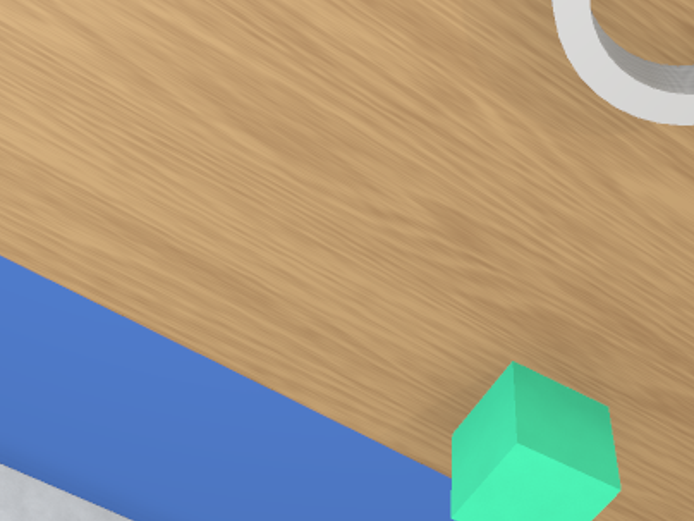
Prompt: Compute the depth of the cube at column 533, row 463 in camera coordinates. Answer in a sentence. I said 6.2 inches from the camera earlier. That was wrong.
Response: That's 17.6 inches.

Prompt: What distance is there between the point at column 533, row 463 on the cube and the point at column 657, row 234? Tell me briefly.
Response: Around 4.2 inches.

